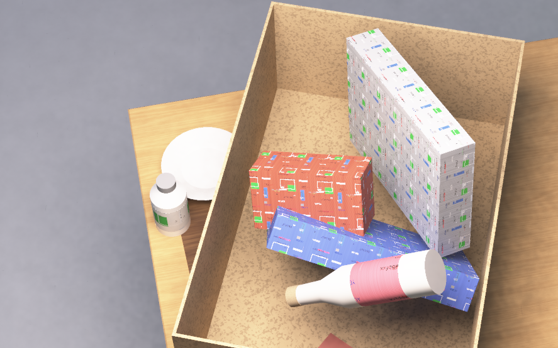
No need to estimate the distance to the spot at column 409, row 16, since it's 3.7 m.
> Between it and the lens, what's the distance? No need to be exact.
3.7 m
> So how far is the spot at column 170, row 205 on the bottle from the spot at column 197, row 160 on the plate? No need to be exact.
roughly 0.2 m
